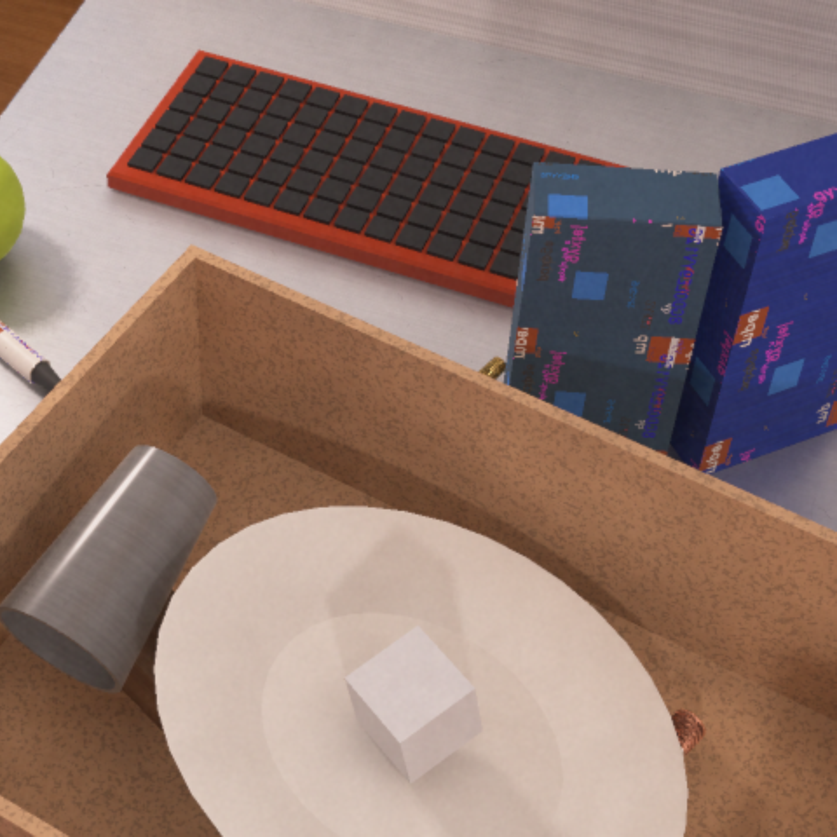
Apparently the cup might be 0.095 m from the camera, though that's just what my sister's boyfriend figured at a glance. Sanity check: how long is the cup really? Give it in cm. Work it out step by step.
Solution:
Distance ≈ 85.0 cm
Opposite edges: (50, 663), (165, 452)
Apparent size = √((165 - 50)² + (663 - 452)²) = 240 px
Focal length ≈ 1870 px
Real size = distance × apparent size / focal length = 85.0 × 240 / 1870 = 10.9 cm
